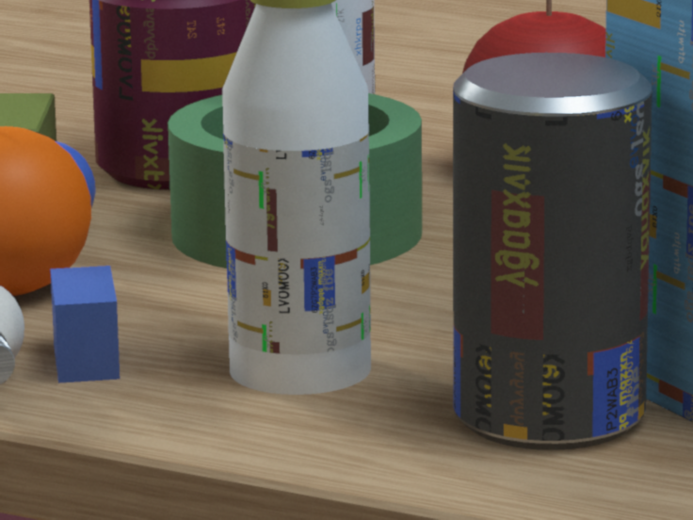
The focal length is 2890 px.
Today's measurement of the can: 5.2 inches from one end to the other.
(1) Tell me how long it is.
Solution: You said it's 5.2 inches.
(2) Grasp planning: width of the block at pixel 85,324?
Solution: 0.9 inches wide.
